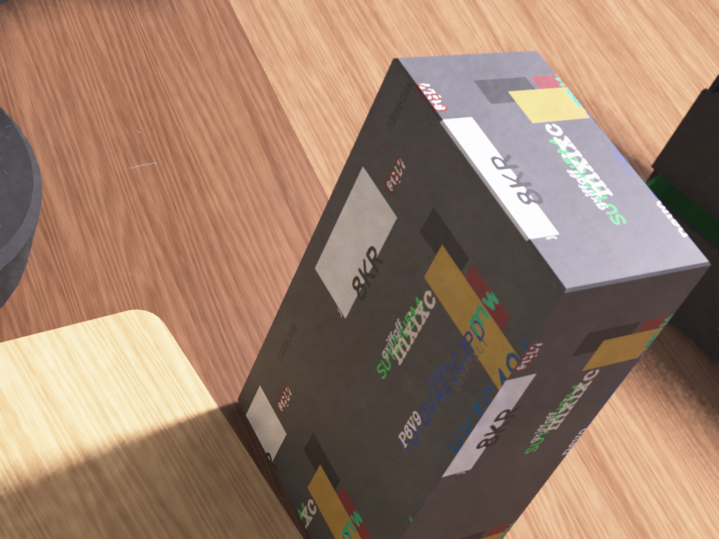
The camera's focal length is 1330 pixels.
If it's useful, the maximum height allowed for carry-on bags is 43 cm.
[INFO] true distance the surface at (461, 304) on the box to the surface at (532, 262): 3.5 cm
